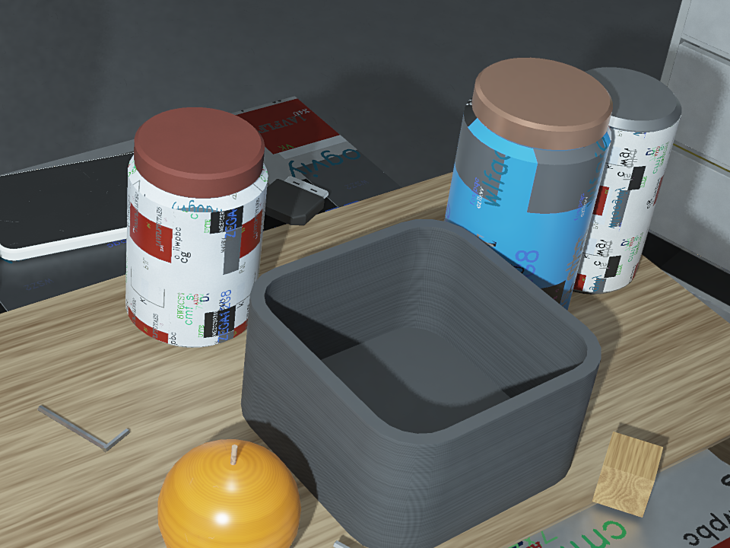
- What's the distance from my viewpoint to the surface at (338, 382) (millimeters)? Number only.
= 675
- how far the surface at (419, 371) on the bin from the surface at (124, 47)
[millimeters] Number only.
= 1900
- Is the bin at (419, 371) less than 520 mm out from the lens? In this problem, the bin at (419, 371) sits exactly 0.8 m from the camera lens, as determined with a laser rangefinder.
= No
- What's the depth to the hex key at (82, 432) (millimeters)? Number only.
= 734
